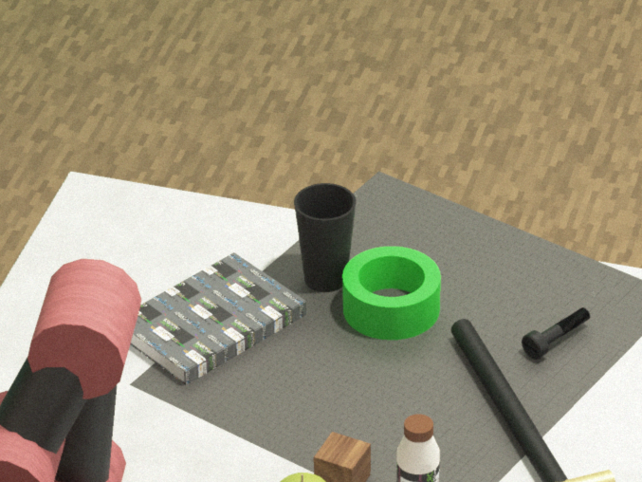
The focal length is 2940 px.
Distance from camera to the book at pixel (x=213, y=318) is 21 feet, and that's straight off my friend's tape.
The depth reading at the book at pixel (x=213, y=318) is 21 feet.
